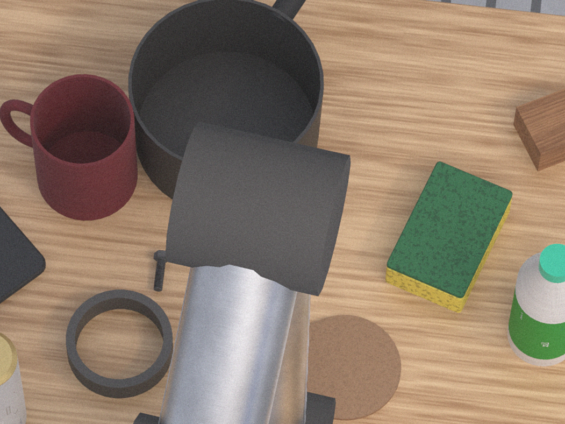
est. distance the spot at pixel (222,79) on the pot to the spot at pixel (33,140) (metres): 0.22
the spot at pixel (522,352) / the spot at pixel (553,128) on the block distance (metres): 0.21
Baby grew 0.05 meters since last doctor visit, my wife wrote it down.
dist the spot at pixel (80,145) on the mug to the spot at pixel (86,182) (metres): 0.1
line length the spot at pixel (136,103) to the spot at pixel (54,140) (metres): 0.08
